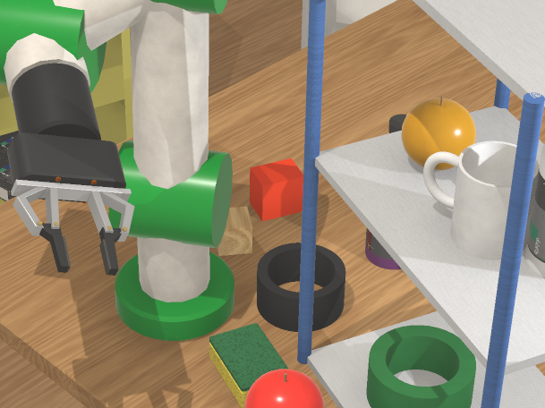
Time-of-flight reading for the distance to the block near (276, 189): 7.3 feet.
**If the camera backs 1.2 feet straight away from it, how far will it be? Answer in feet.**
8.5

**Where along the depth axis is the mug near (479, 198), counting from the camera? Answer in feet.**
5.3

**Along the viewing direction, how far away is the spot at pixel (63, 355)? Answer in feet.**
6.6

